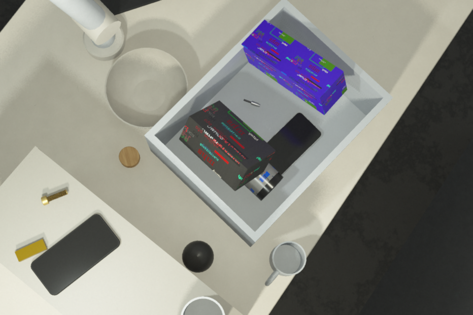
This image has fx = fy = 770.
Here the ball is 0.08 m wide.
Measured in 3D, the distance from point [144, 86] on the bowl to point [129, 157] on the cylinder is 0.2 m.
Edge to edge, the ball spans 0.08 m.
